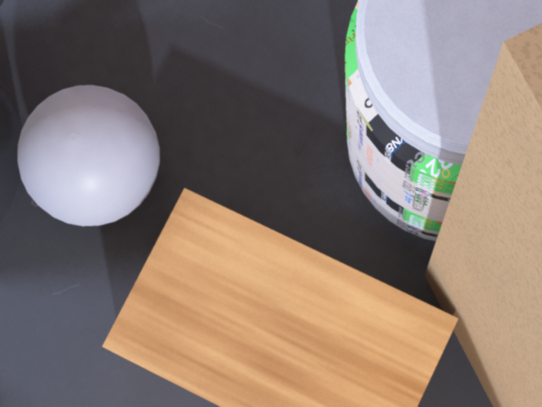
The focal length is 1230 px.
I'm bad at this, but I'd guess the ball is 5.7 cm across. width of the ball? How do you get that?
Depth ≈ 38.5 cm
Endpoints: (25, 187), (150, 124)
Size in pixels = √((150 − 25)² + (187 − 124)²) = 140 px
True size = depth × size in pixels / focal length = 38.5 × 140 / 1230 = 4.4 cm
